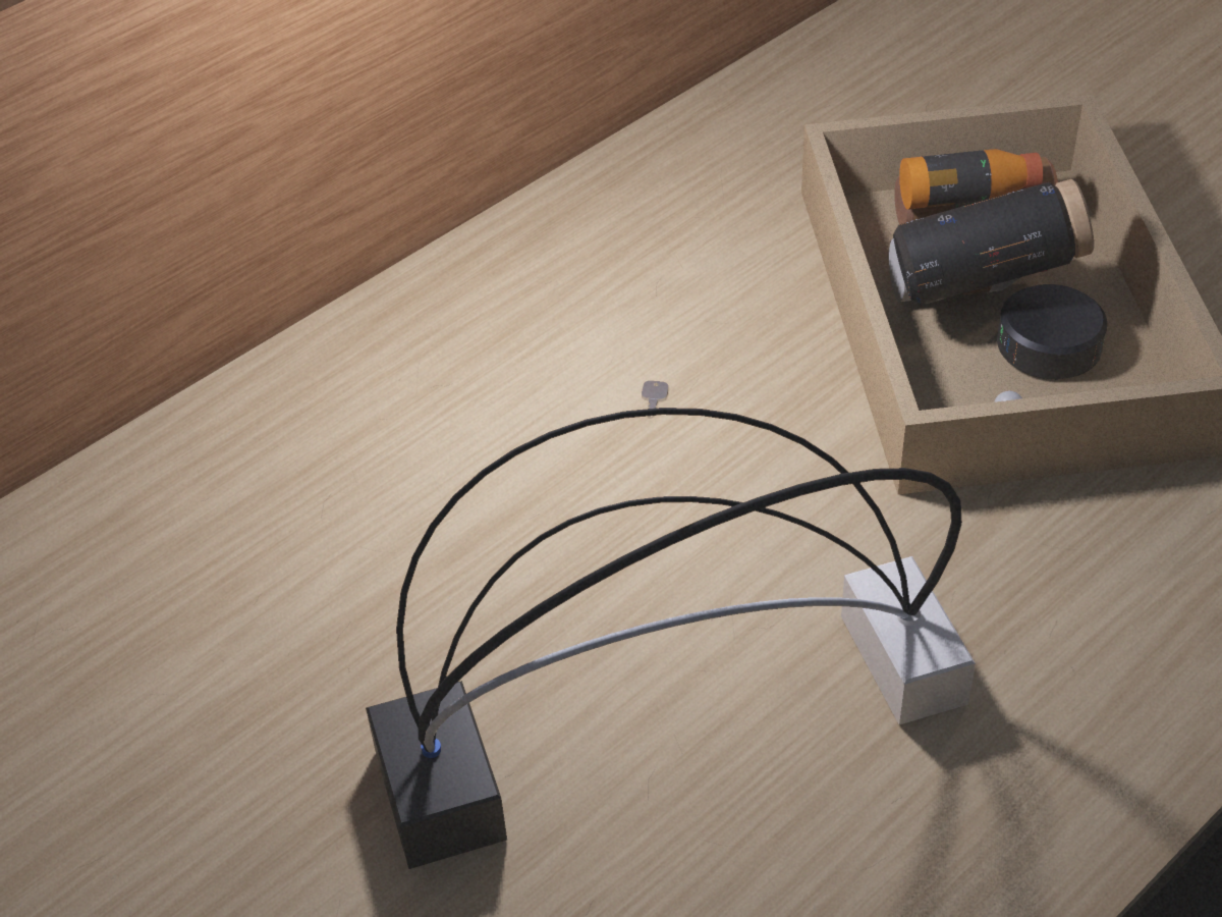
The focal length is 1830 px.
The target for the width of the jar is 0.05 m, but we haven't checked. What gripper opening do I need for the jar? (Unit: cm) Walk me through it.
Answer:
Distance ≈ 145.0 cm
Edge pixels: (983, 201), (1005, 280)
Span in the image = √((1005 - 983)² + (280 - 201)²) = 82 px
True span = distance · span in the image / focal length = 145.0 · 82 / 1830 = 6.5 cm
